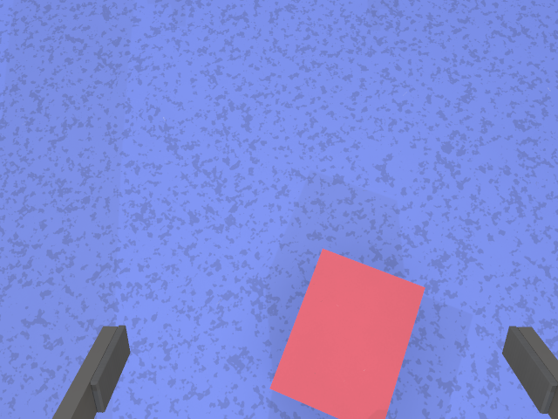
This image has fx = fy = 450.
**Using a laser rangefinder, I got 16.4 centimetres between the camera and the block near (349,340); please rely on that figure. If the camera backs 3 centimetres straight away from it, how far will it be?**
19.4 centimetres.

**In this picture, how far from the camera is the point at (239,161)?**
21.9 centimetres.

